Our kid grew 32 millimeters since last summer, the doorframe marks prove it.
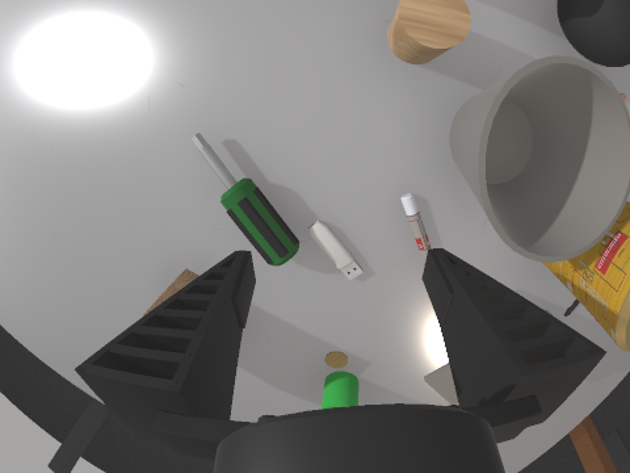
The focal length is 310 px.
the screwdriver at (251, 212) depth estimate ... 187 millimeters
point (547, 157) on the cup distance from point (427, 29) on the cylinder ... 112 millimeters
